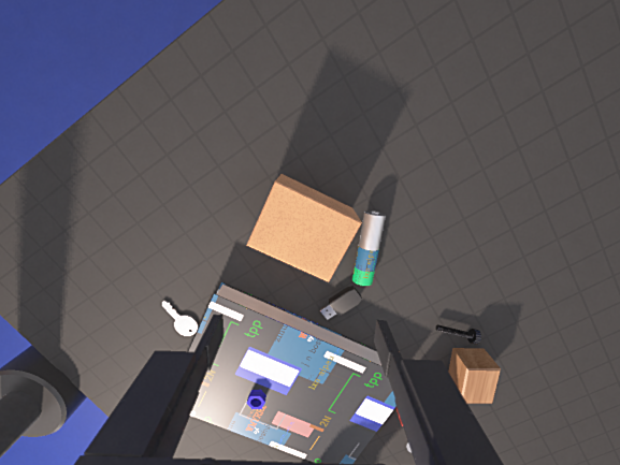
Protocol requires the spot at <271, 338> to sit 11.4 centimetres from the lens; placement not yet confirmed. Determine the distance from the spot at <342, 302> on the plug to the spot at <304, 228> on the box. About 10 centimetres, straight-line.
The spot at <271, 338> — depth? I'd say 28.2 centimetres.
